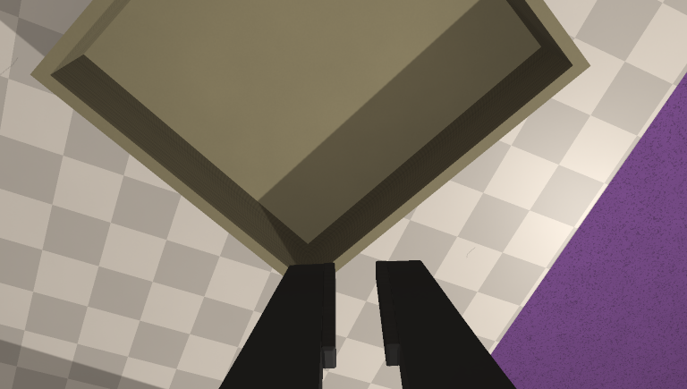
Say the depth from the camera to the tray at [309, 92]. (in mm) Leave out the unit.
250
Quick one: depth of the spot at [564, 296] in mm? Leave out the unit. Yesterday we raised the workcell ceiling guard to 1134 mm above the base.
1472
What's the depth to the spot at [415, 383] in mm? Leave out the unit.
78
